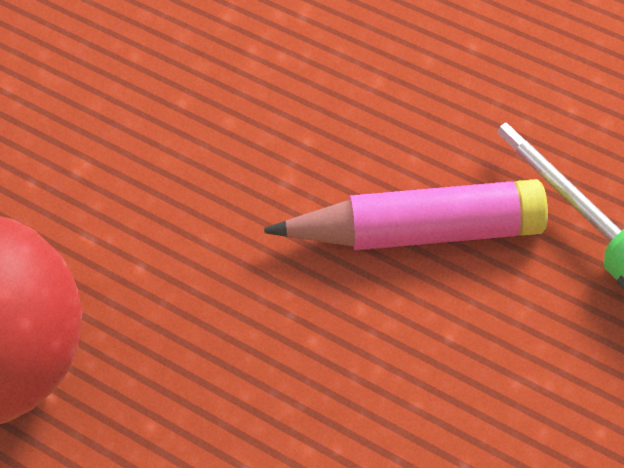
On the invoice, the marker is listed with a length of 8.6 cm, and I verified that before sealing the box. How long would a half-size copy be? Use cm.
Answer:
4.3
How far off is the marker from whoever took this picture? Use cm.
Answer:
36.7
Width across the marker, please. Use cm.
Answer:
1.6
